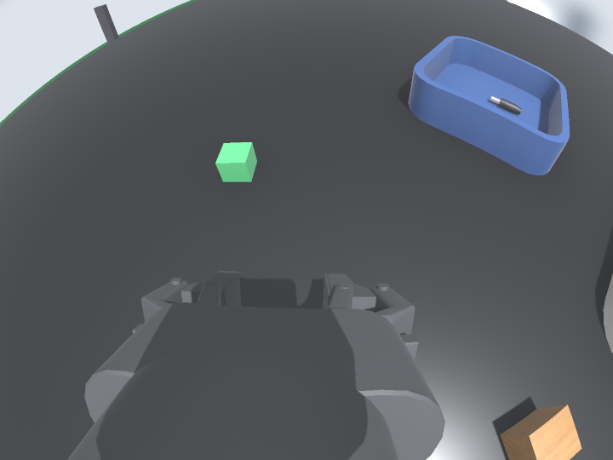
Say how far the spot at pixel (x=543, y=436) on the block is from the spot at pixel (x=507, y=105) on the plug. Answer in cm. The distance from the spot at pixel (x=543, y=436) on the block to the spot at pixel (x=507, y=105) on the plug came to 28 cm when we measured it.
28 cm
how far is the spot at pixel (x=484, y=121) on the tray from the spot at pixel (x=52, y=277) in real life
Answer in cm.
It comes to 36 cm.
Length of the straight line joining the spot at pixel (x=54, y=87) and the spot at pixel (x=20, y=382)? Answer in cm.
59.7 cm
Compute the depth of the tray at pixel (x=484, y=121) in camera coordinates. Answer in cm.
It's 19.6 cm away.
